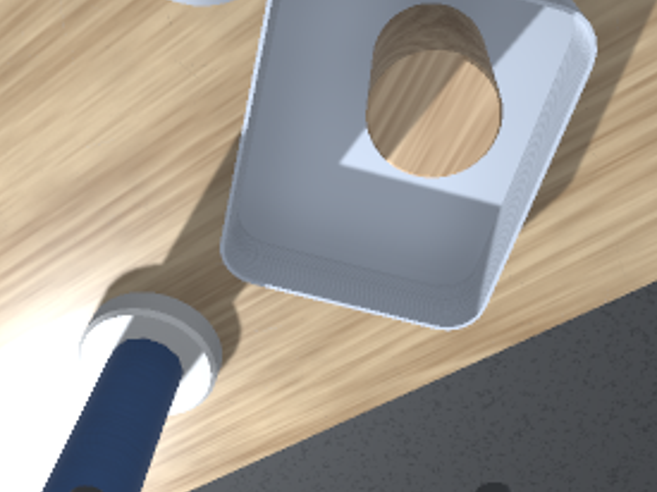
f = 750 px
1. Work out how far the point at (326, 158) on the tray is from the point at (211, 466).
10.6 in.
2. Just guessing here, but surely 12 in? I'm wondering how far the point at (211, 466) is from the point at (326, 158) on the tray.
10.6 in.
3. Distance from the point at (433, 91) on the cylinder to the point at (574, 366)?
43.8 in.
